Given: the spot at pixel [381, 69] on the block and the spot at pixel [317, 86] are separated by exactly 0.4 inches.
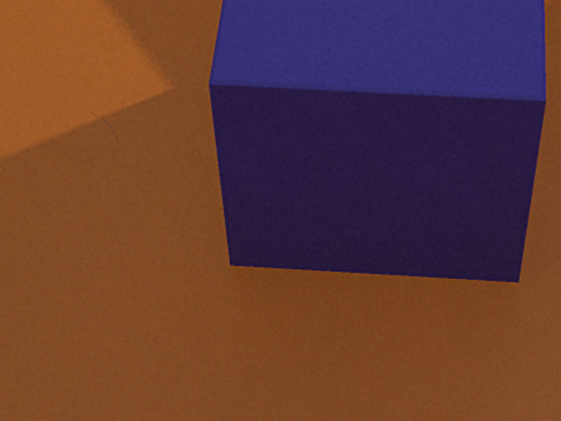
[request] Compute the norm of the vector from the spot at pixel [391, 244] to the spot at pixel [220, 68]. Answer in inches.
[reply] It comes to 1.9 inches.
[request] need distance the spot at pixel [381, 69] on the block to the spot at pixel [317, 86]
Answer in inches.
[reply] From what you told me, 0.4 inches.
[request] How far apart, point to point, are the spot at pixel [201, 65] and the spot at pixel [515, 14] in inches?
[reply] I get 3.2 inches.
